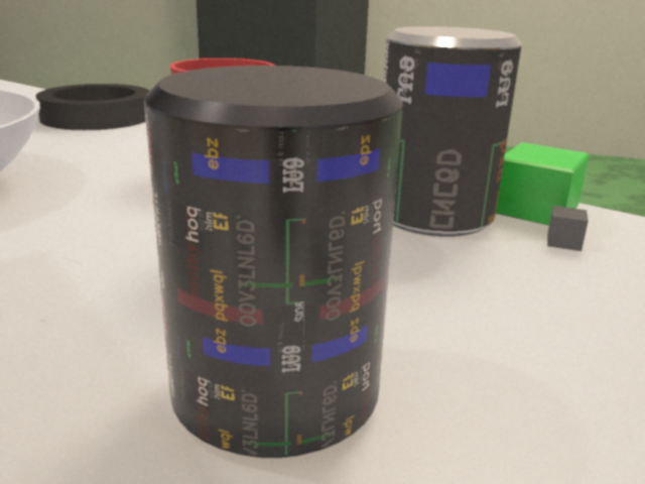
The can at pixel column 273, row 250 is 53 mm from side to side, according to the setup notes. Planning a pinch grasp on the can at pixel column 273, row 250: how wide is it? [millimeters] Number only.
53
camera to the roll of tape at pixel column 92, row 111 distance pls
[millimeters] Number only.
425
